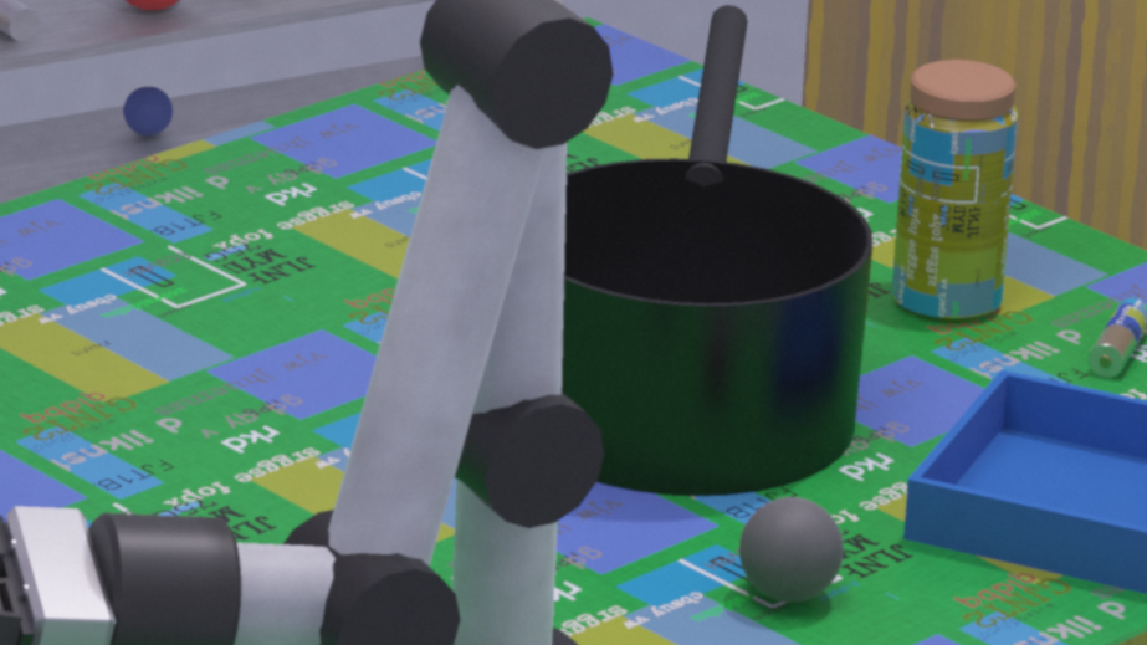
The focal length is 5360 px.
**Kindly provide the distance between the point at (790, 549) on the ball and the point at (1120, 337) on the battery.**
0.38 m.

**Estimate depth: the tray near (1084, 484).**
2.93 m.

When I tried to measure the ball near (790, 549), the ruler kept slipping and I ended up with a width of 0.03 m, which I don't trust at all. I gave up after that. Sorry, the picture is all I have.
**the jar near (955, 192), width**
0.06 m.

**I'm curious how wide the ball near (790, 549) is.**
0.05 m.

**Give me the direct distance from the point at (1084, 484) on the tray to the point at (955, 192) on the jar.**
0.23 m.

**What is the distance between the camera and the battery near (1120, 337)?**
3.06 m.

